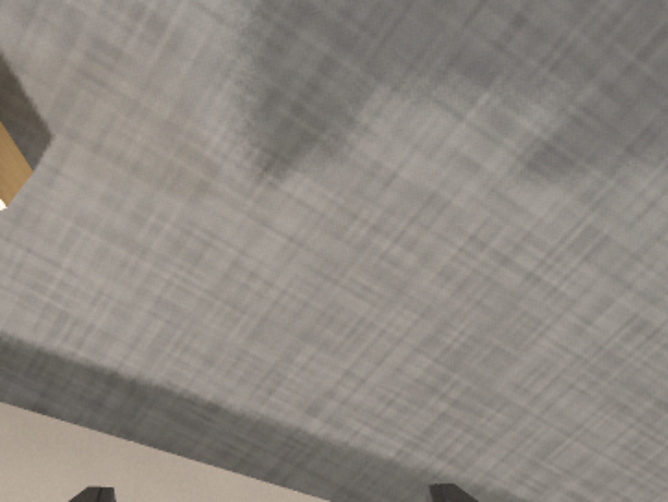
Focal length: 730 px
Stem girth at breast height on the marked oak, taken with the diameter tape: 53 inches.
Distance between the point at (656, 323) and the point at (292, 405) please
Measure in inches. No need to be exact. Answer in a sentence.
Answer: My estimate is 5 inches.
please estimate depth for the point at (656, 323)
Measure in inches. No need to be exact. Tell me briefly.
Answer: Roughly 9 inches.
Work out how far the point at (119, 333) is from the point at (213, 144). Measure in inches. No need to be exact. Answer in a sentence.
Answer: My estimate is 3 inches.
